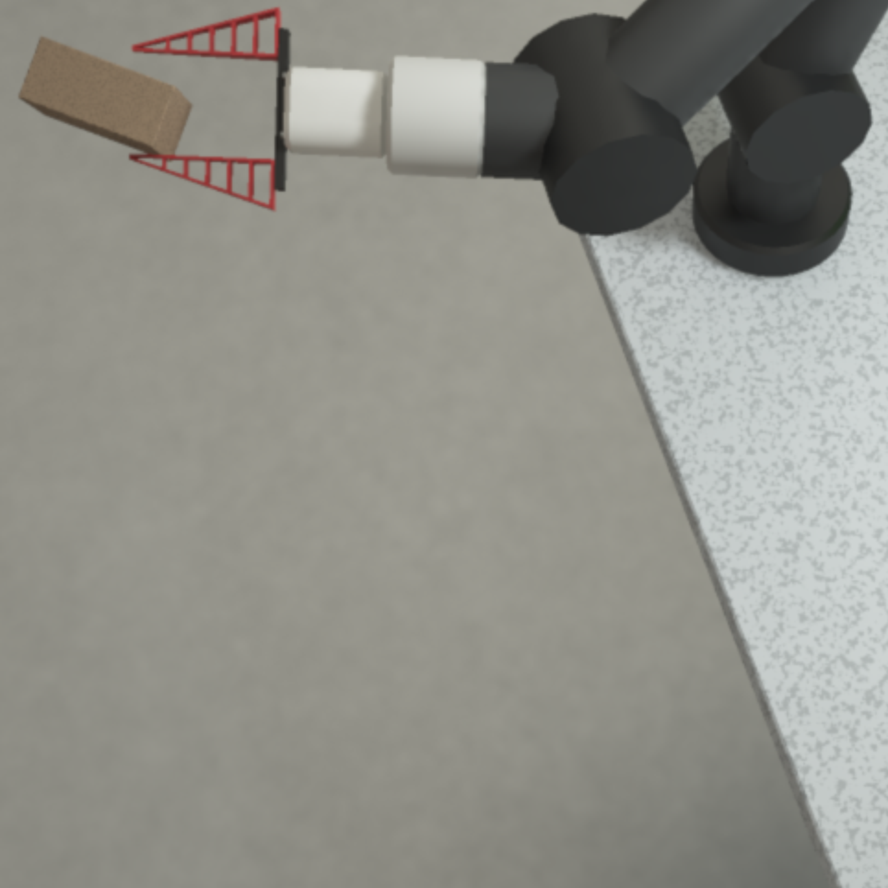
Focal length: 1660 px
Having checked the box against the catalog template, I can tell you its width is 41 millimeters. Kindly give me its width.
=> 41 millimeters.
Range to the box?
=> 925 millimeters.
